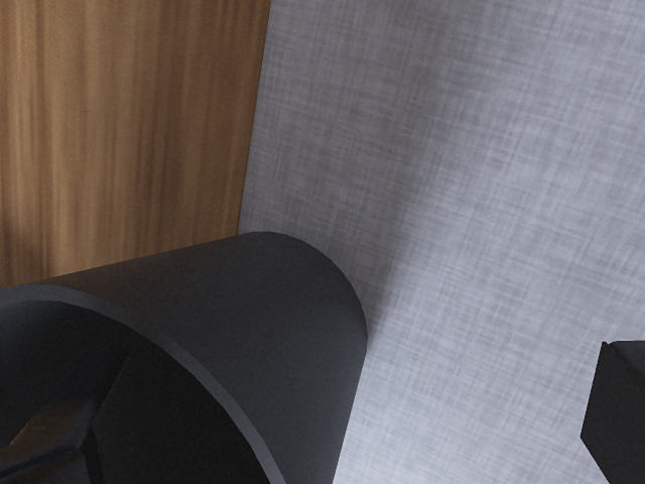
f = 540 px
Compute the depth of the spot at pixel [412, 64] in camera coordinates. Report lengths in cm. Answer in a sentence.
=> Along the camera's viewing axis, the spot at pixel [412, 64] is 13 centimeters out.
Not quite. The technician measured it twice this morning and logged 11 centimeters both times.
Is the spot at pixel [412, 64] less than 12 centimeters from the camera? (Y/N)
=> Y
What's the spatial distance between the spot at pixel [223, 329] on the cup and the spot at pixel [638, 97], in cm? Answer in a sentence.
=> A straight line from the spot at pixel [223, 329] on the cup to the spot at pixel [638, 97] would be 8 centimeters long.
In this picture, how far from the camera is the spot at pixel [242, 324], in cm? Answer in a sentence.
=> Measured from the camera, the spot at pixel [242, 324] is 8 centimeters away.
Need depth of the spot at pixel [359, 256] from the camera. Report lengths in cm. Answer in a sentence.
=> Seen from the camera, the spot at pixel [359, 256] lies at a depth of 13 centimeters.
